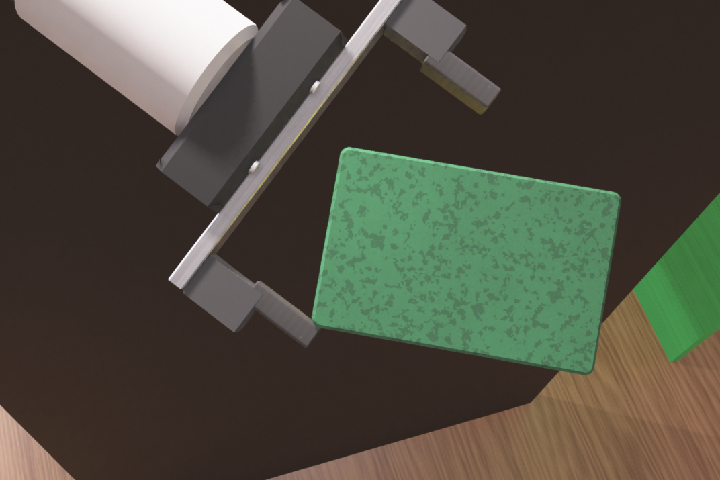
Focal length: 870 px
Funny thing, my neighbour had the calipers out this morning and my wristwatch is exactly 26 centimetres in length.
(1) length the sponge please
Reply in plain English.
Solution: Maybe 9.2 centimetres.
